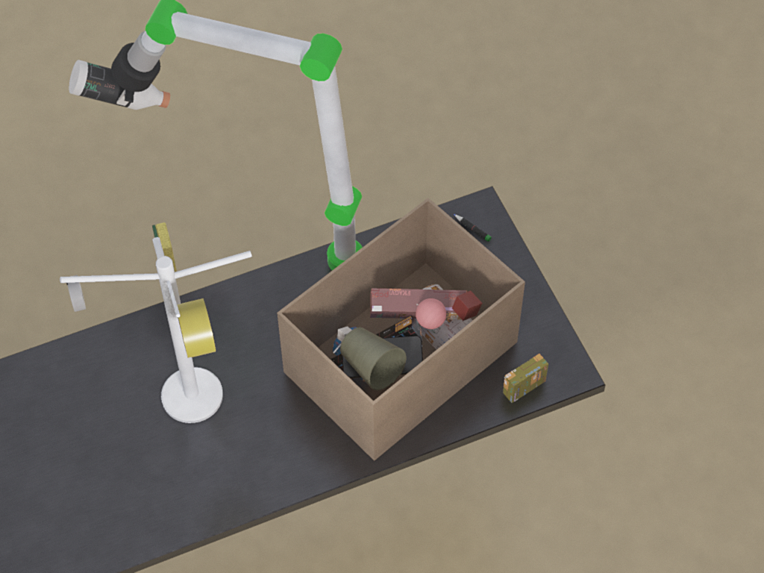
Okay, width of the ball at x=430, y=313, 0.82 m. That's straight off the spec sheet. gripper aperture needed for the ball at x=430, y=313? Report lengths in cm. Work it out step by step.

0.82 m can't be right, so I'll go by the picture.
Distance ≈ 301.0 cm
Opposite edges: (415, 313), (445, 313)
Span in the image = 445 - 415 = 30 px
Focal length ≈ 1630 px
Actual span = distance × span in the image / focal length = 301.0 × 30 / 1630 = 5.5 cm
